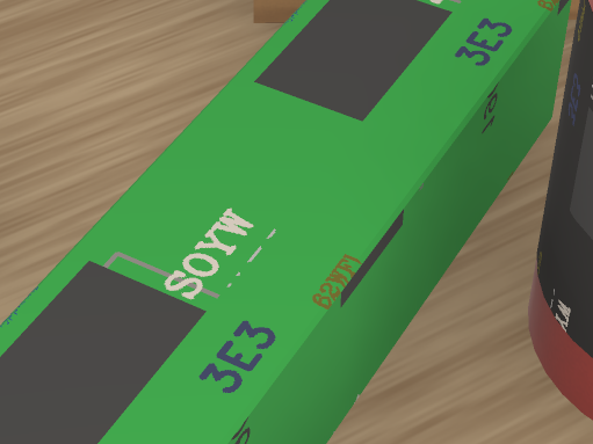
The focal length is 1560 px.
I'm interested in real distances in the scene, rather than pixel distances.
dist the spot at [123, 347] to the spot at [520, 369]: 0.08 meters
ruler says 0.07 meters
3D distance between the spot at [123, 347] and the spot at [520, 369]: 0.07 meters
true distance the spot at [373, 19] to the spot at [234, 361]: 0.08 meters
